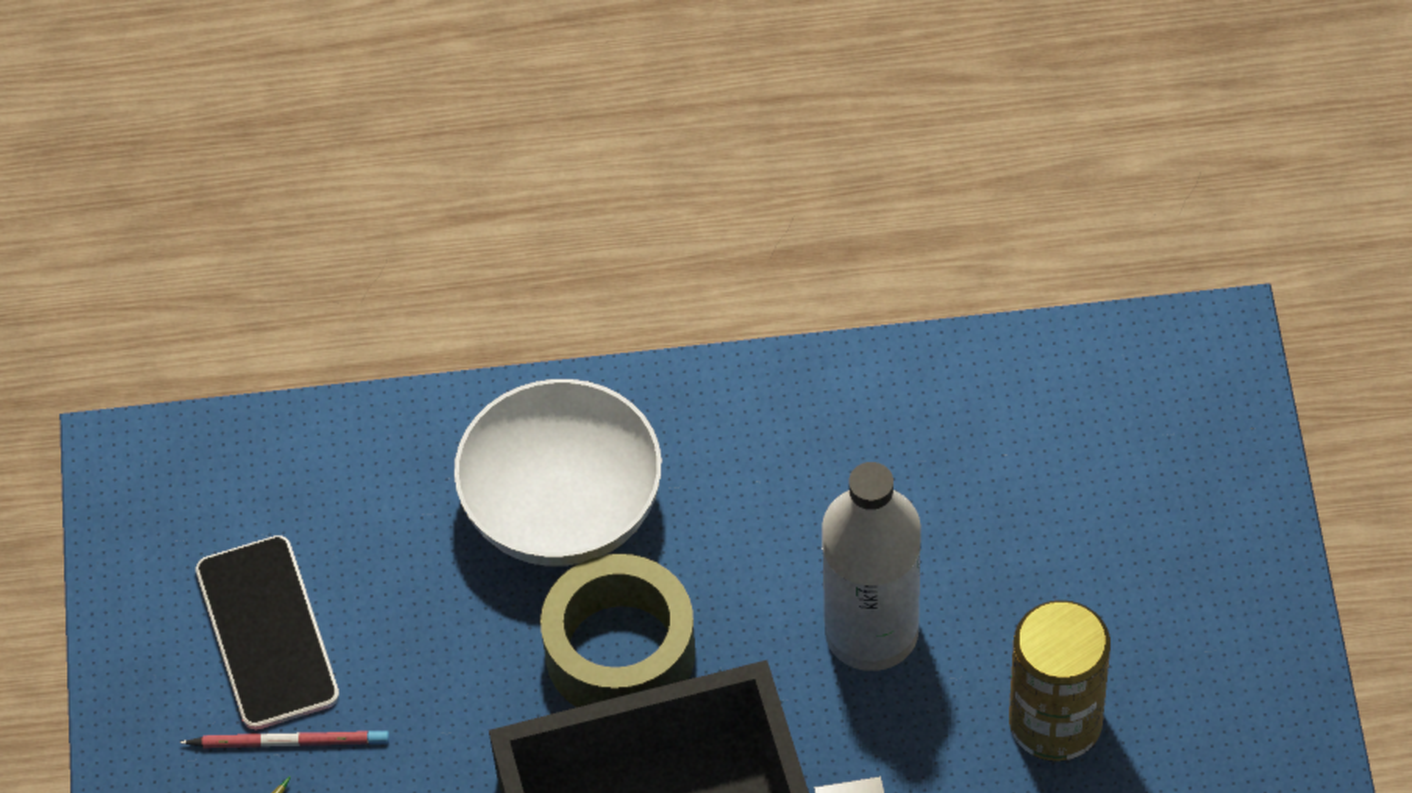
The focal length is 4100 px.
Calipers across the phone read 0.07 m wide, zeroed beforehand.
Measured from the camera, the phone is 2.97 m away.
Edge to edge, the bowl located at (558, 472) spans 0.15 m.
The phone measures 0.07 m across.
